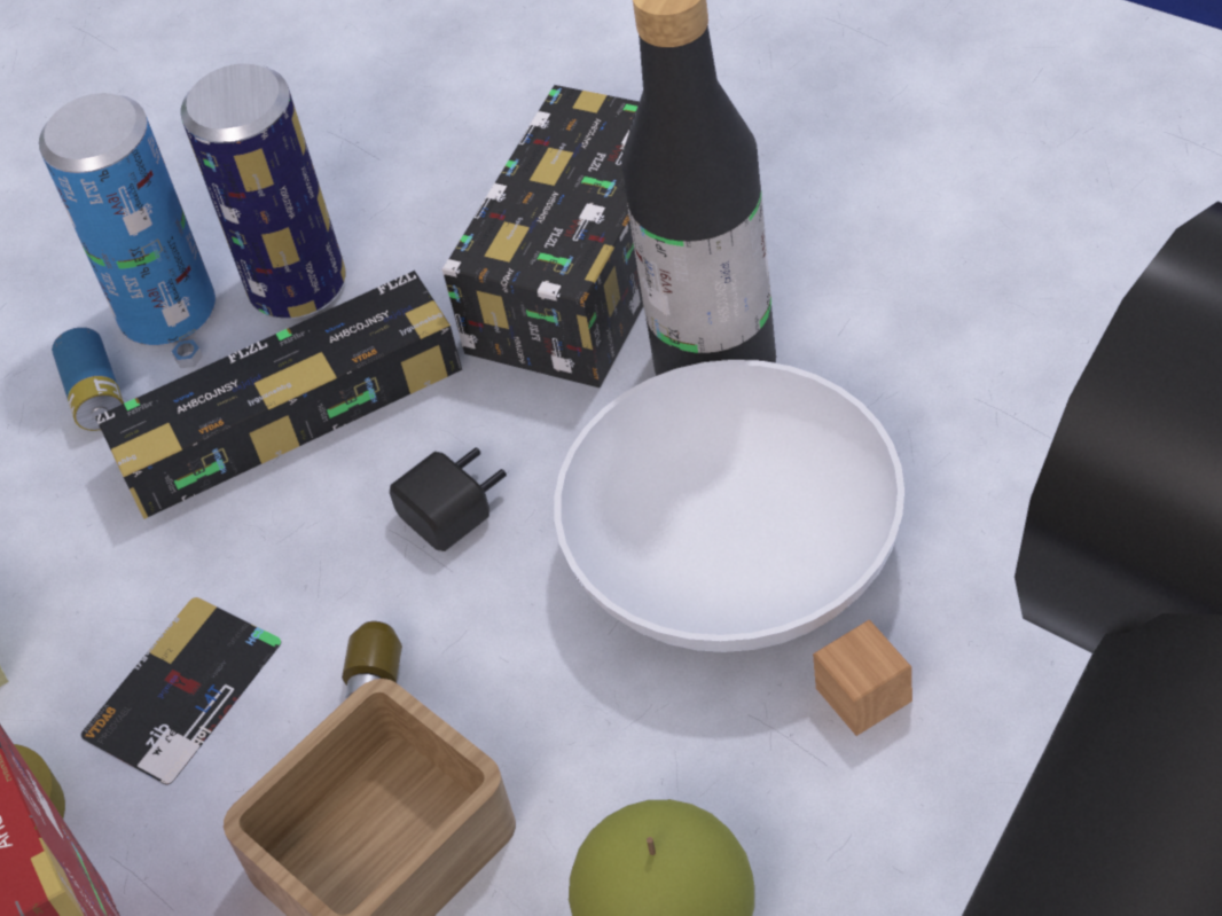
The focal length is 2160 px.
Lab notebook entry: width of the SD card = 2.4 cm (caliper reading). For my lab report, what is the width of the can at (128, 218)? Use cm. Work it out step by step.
Distance ≈ 105.4 cm
Edges: (80, 239), (178, 200)
Span in the image = √((178 − 80)² + (239 − 200)²) = 105 px
True span = distance × span in the image / focal length = 105.4 × 105 / 2160 = 5.1 cm
